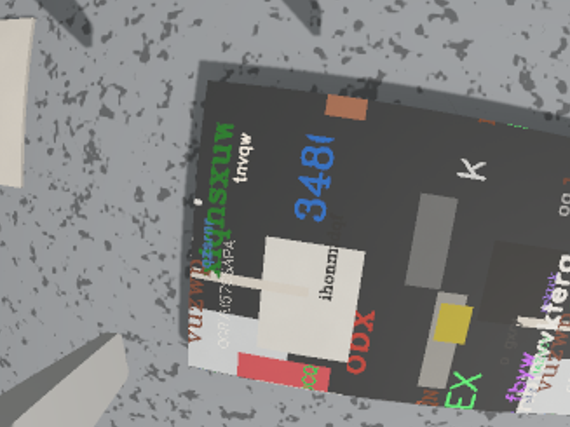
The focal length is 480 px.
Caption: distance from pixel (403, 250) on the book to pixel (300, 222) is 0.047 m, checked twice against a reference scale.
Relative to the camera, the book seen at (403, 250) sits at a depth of 0.207 m.
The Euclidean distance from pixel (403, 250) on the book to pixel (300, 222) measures 0.047 m.
